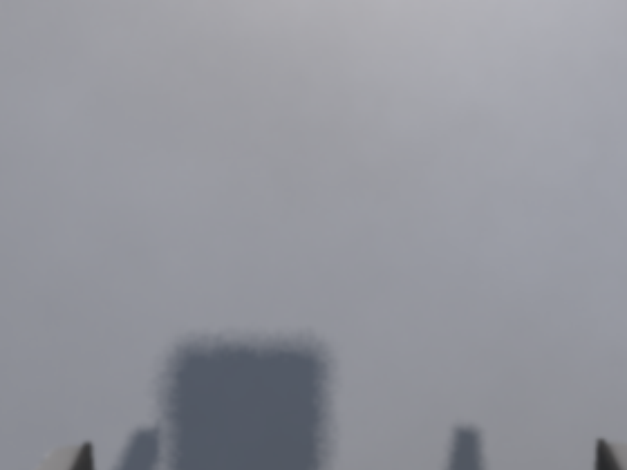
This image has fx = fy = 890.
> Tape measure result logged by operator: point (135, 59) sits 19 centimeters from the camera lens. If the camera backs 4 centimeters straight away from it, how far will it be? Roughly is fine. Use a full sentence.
That comes to 23 centimeters.
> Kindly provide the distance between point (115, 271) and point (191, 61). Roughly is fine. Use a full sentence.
A straight line from point (115, 271) to point (191, 61) would be 5 centimeters long.
